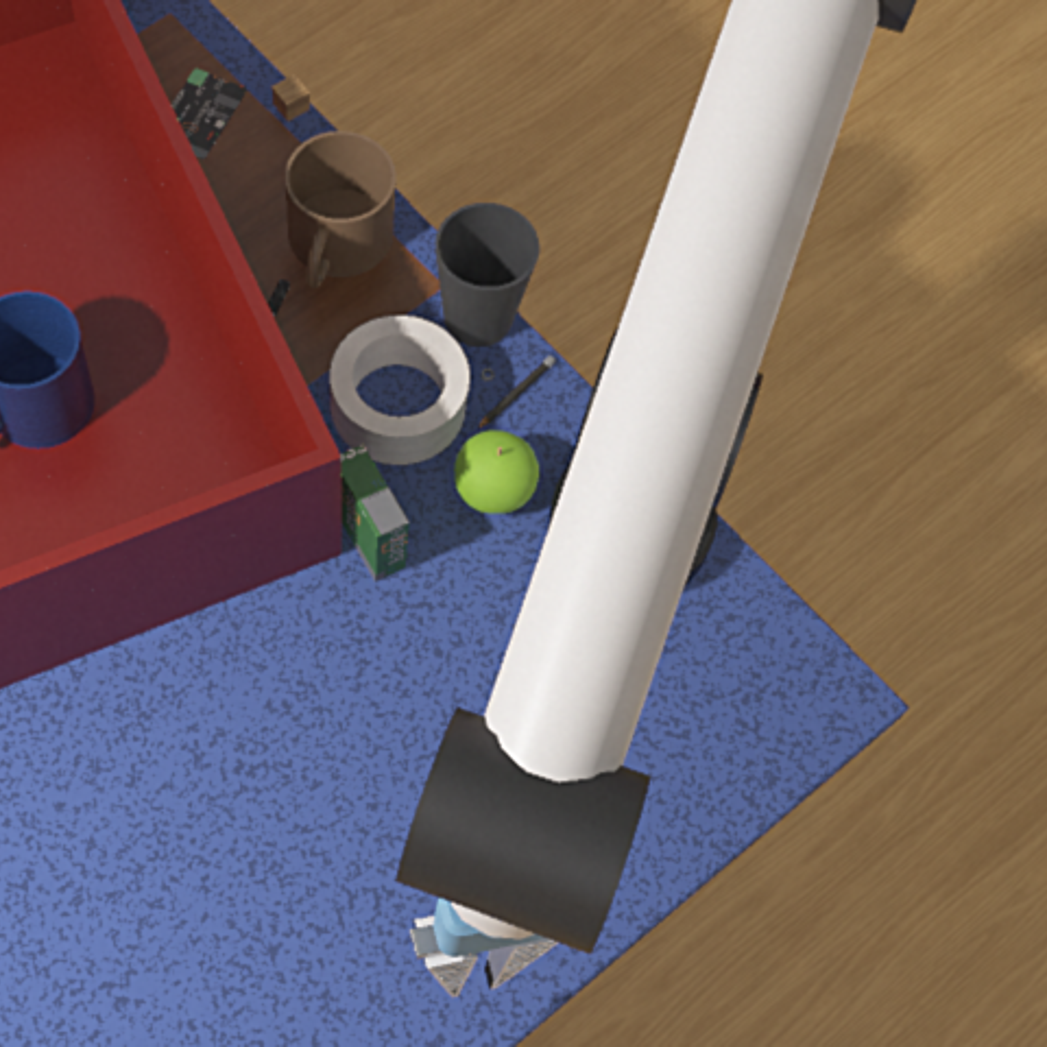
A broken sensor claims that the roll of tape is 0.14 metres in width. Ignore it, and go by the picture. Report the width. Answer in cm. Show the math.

Depth ≈ 145.4 cm
Endpoints: (332, 390), (465, 390)
Span in pixels = 465 - 332 = 133 px
Focal length ≈ 1820 px
Real span = depth * span in pixels / focal length = 145.4 * 133 / 1820 = 10.6 cm
